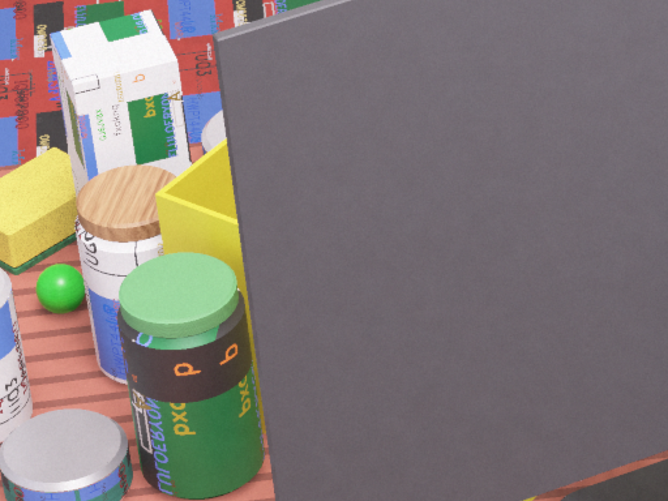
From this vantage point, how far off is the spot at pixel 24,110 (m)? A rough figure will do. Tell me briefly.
4.5 meters from the camera.
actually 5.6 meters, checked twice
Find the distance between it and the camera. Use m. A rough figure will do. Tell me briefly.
5.6 meters from the camera.
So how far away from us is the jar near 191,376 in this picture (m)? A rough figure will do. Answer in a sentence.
It's 3.2 meters away.
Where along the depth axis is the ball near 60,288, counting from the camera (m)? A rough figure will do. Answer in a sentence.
It's 3.5 meters away.
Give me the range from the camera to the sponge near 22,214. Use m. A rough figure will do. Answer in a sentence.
The camera is 3.5 meters from the sponge near 22,214.
